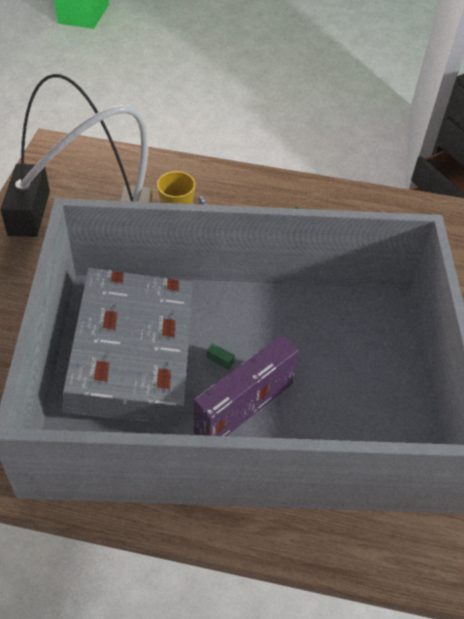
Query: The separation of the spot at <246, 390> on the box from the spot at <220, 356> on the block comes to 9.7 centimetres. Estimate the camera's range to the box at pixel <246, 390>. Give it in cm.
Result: Approx. 75.8 centimetres
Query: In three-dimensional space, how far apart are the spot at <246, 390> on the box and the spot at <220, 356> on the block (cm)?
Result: 9.7 centimetres
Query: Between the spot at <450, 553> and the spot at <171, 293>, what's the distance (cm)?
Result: Approx. 40.3 centimetres
